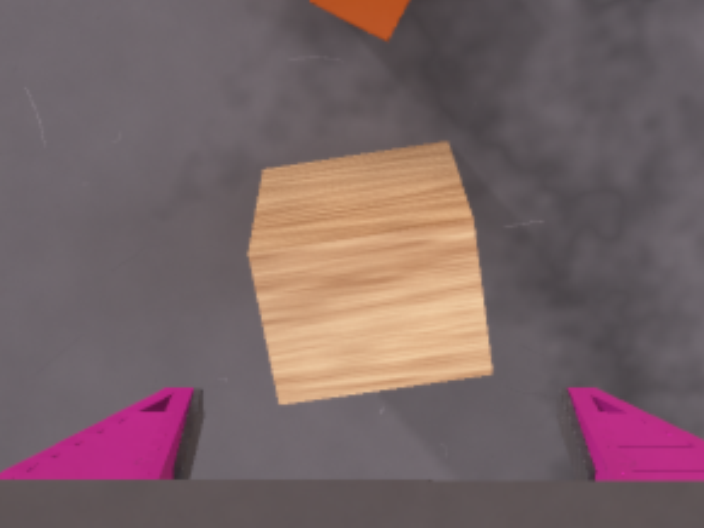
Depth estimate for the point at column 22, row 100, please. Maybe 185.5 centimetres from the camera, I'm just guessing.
30.1 centimetres
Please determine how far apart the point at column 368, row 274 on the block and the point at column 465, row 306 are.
2.4 centimetres
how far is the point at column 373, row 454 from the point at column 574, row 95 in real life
12.6 centimetres
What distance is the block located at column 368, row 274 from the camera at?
25.8 centimetres
